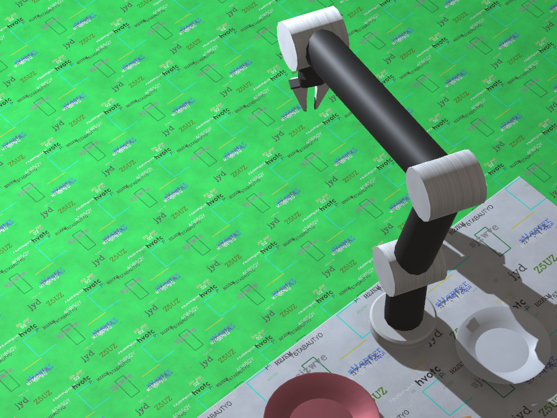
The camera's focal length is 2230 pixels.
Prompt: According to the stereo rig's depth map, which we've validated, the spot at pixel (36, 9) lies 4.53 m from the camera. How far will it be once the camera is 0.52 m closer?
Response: 4.01 m.

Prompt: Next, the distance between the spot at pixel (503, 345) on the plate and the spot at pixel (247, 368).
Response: Around 0.85 m.

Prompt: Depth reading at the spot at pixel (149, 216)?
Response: Around 4.21 m.

